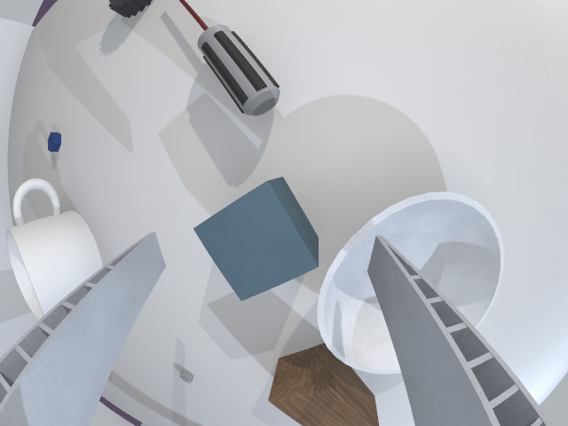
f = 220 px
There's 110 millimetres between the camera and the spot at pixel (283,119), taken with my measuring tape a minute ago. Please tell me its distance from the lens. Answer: 110 millimetres
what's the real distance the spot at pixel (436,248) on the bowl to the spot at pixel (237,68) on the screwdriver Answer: about 142 millimetres
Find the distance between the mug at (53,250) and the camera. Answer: about 106 millimetres
